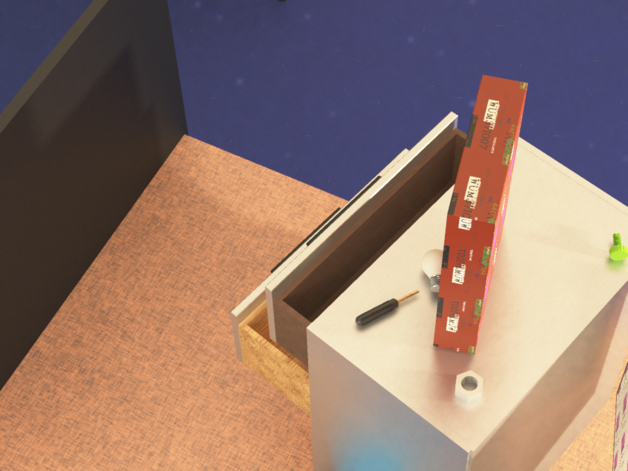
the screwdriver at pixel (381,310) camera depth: 1.71 m
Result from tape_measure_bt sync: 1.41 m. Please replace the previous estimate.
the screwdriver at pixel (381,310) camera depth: 1.41 m
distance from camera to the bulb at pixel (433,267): 1.42 m
